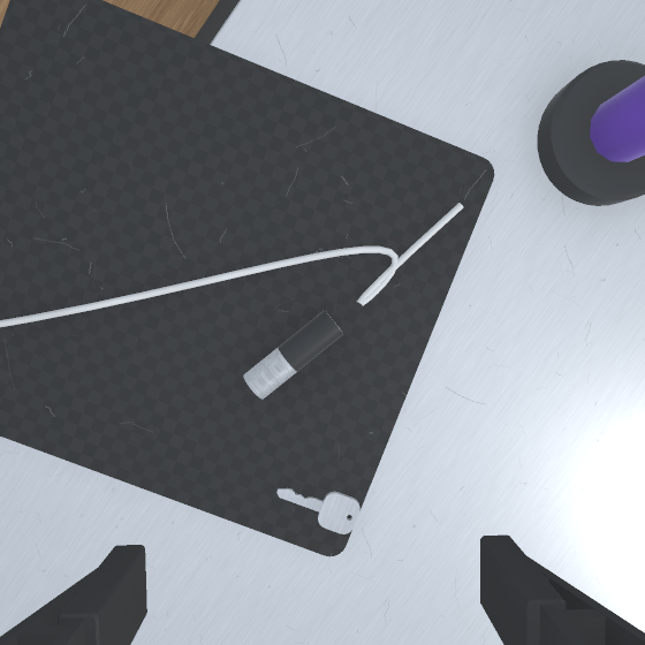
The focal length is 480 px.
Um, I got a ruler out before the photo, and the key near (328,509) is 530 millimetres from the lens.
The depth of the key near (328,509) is 530 millimetres.
